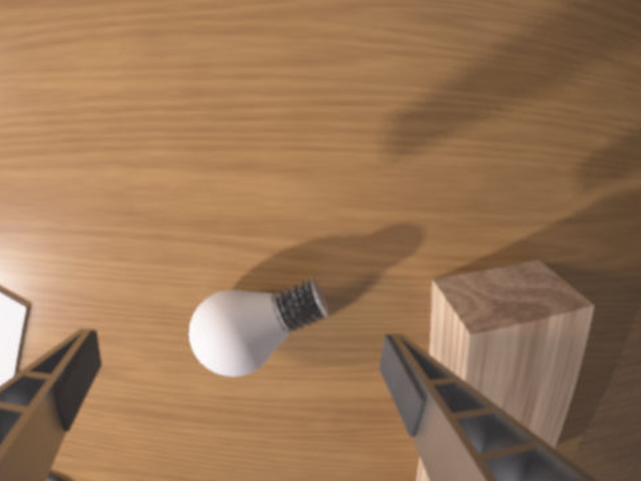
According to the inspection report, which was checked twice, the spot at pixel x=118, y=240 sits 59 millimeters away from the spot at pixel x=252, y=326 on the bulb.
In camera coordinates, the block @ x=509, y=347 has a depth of 128 millimeters.
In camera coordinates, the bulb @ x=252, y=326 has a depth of 133 millimeters.
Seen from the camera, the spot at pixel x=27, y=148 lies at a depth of 131 millimeters.
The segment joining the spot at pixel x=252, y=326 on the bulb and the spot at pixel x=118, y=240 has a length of 59 millimeters.
